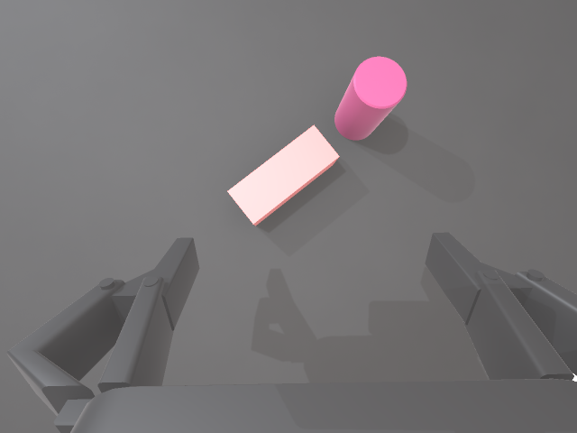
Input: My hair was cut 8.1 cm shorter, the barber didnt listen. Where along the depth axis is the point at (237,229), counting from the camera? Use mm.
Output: 228
